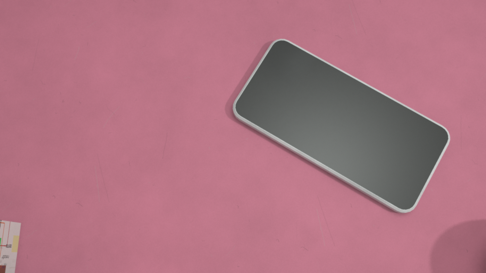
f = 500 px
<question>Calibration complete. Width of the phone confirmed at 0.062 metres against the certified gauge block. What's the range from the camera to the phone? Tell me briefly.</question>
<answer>0.313 metres from the camera.</answer>
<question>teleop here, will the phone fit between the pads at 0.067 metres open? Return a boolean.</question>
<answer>true</answer>
